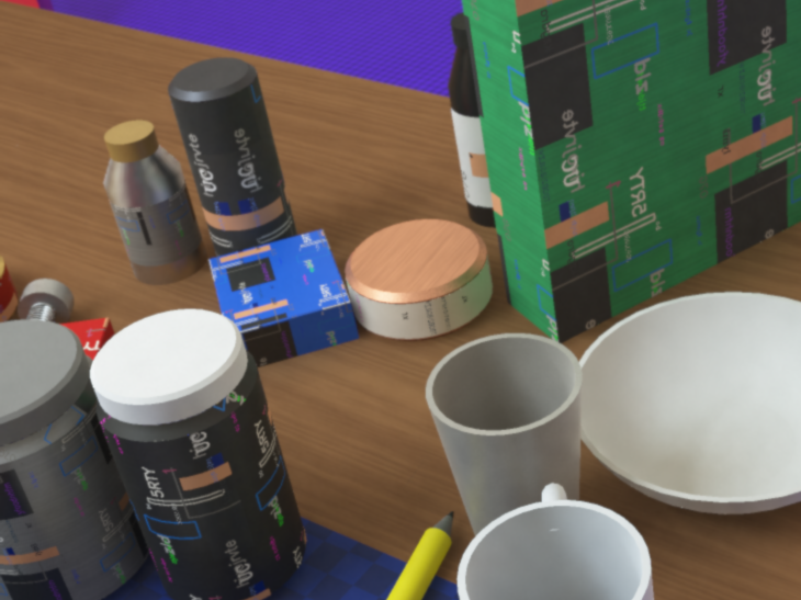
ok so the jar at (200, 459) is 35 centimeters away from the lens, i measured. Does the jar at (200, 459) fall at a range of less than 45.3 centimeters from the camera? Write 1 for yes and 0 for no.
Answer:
1
